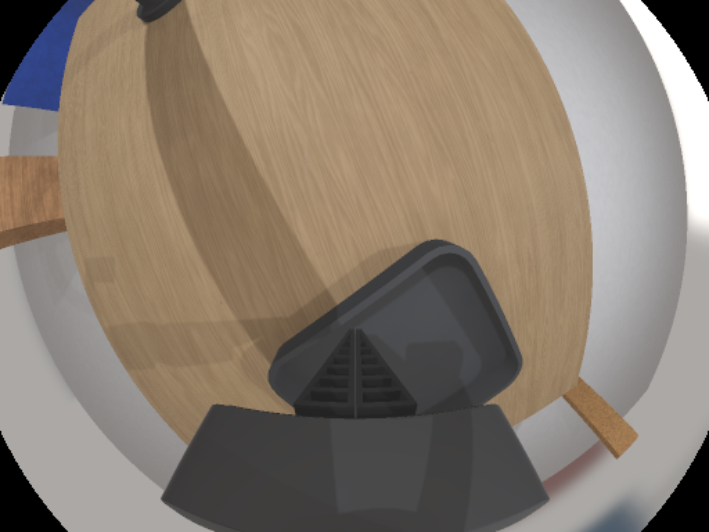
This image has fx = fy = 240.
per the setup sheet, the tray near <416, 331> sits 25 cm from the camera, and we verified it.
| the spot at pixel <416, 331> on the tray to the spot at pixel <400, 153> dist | 18.3 cm |
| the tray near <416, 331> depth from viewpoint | 25 cm |
